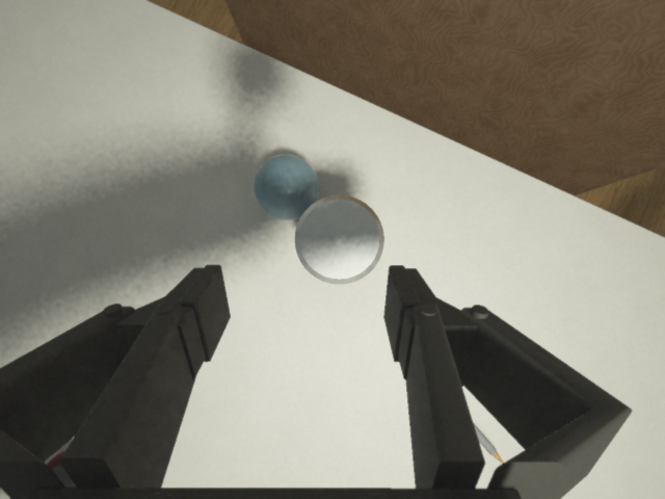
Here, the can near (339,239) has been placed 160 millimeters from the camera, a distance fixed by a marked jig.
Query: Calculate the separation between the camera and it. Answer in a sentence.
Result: The camera depth at the can near (339,239) is 160 millimeters.
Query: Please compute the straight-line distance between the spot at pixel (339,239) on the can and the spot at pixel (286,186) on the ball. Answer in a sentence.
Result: A string stretched from the spot at pixel (339,239) on the can to the spot at pixel (286,186) on the ball would measure 69 millimeters.
